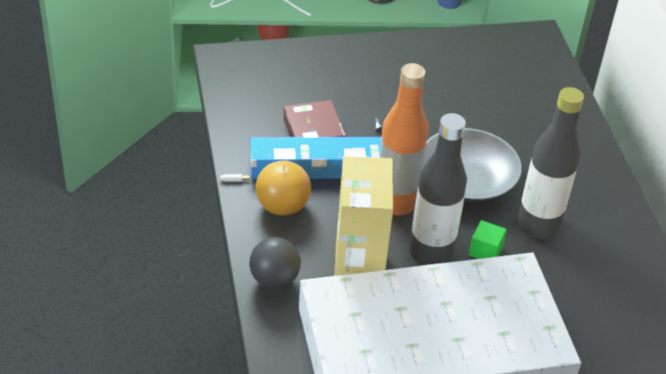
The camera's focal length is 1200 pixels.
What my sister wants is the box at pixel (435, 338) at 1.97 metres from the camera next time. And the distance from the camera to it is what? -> 1.45 metres
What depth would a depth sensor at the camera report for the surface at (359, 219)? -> 1.46 metres
